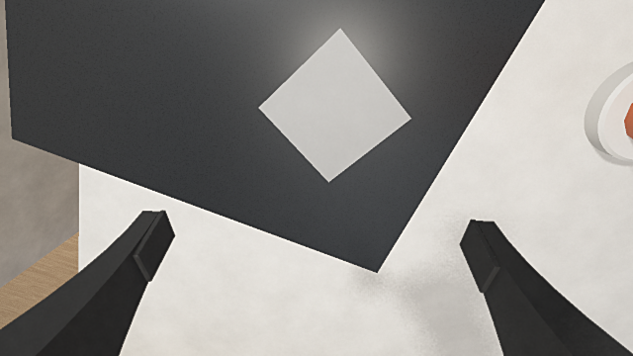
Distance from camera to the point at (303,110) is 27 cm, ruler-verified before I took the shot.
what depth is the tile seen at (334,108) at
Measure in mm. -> Approximately 267 mm
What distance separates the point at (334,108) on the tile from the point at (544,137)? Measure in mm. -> Approximately 182 mm
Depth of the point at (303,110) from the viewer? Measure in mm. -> 270 mm
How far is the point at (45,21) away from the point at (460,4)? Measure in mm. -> Approximately 337 mm
